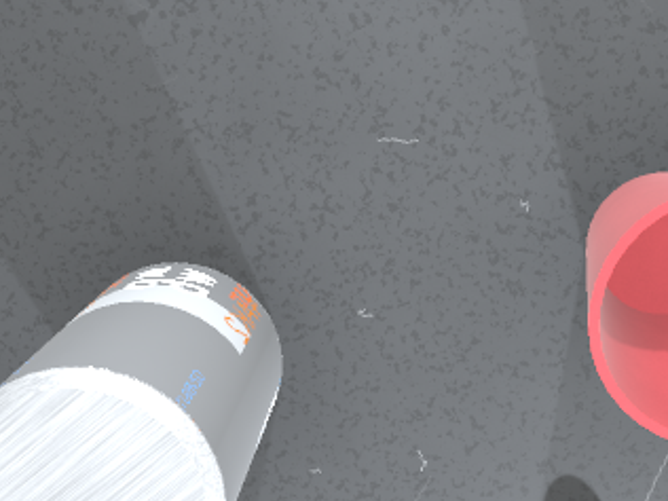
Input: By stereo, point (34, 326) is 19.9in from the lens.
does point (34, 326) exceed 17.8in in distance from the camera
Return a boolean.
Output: True
